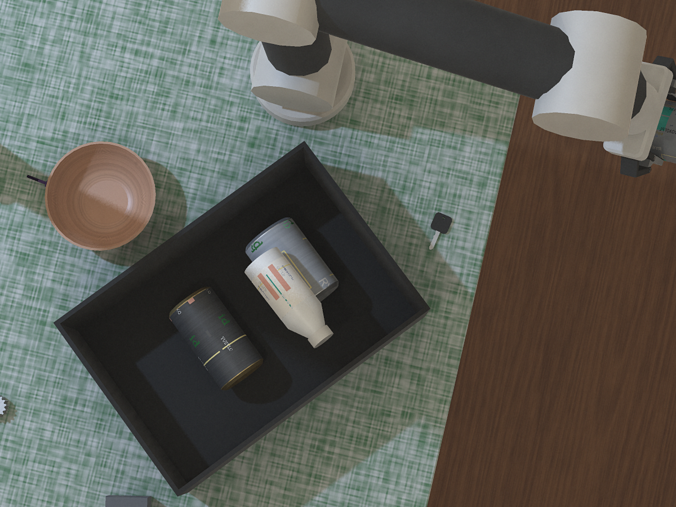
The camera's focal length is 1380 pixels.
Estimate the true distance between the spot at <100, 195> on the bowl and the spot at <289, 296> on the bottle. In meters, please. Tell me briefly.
My estimate is 0.32 meters.
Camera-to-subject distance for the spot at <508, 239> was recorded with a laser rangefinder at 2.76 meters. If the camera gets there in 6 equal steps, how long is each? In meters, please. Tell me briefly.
Going by the figure you gave, it's 0.46 meters.
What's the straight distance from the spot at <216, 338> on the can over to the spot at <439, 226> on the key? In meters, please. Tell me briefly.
Straight line: 0.33 meters.
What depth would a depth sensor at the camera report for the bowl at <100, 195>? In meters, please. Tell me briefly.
The depth is 1.82 meters.
